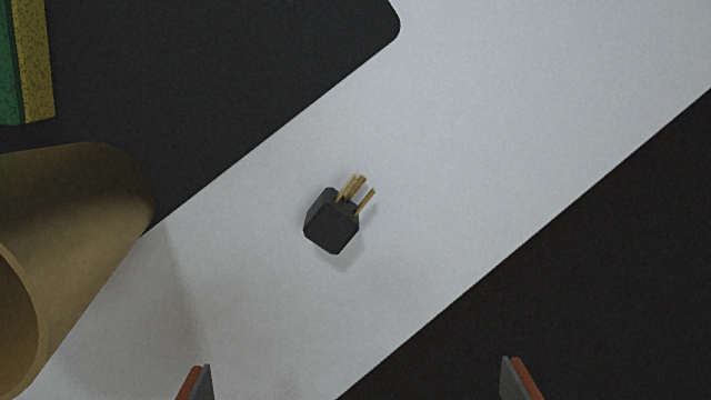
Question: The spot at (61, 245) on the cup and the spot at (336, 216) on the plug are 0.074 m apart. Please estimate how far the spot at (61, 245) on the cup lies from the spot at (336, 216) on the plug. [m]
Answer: 0.074 m

